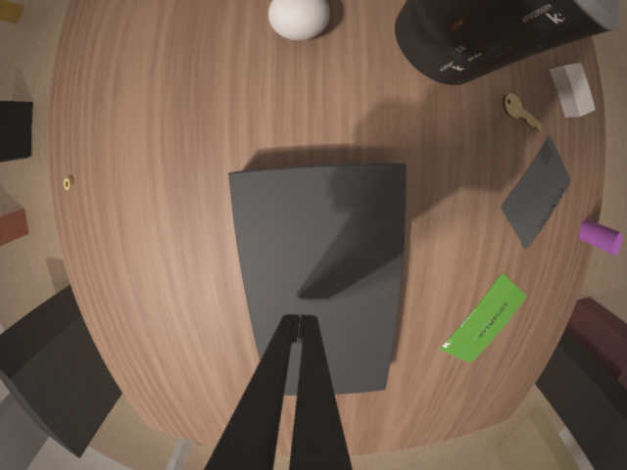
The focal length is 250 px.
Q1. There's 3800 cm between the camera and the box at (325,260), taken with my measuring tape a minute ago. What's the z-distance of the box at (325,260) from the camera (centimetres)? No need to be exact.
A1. About 14 cm, going by the photo. Is 3800 cm a typo?

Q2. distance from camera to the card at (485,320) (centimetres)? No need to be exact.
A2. roughly 18 cm

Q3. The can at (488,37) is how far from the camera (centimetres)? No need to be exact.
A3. roughly 6 cm

